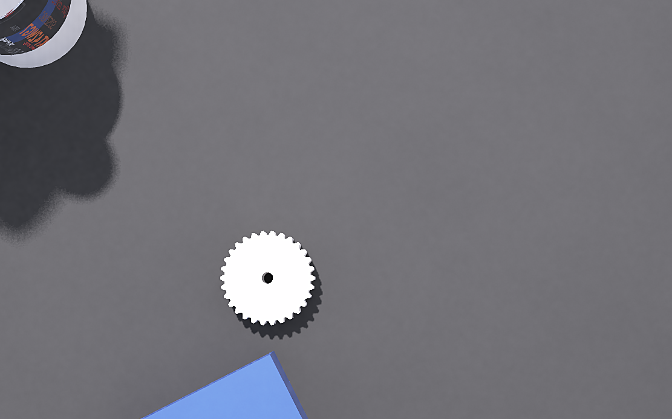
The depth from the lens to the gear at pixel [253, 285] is 0.689 m.
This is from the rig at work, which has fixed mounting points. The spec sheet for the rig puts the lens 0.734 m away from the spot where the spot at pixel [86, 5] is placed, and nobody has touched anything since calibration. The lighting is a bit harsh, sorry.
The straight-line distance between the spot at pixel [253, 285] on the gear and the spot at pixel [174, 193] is 0.067 m.
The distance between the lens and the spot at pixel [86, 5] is 0.734 m.
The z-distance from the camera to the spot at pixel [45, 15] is 0.66 m.
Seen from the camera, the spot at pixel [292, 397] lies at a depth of 0.69 m.
